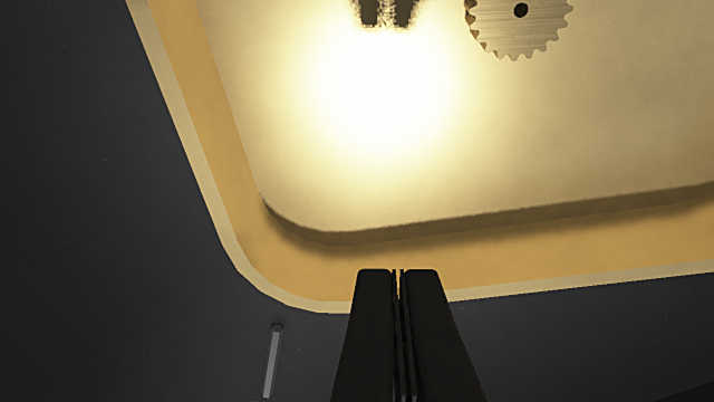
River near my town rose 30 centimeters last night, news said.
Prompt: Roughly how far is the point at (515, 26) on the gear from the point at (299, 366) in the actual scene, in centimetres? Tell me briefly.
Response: Straight-line distance, the point at (515, 26) on the gear to the point at (299, 366): 25.9 centimeters.

